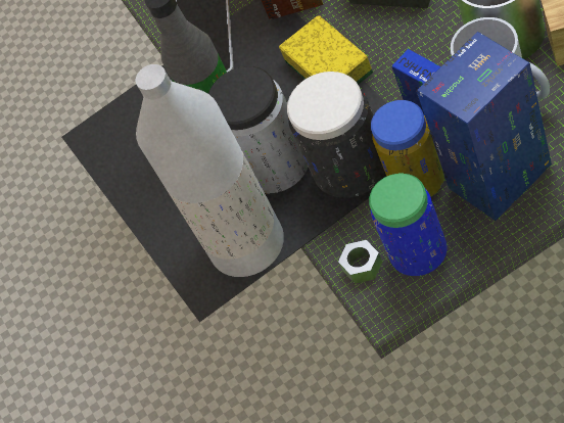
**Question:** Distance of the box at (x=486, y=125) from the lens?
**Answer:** 4.6 ft.

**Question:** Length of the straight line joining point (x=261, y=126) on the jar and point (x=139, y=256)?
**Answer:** 3.4 ft.

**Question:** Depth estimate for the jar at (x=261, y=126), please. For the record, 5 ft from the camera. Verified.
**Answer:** 5 ft.

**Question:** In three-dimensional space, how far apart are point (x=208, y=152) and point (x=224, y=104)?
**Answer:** 0.5 ft.

